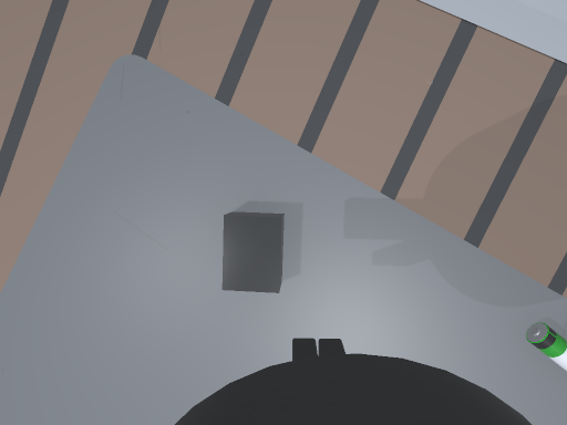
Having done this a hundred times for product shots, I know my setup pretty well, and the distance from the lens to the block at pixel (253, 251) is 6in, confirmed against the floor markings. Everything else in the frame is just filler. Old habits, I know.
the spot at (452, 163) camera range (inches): 6.4
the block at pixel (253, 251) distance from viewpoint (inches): 6
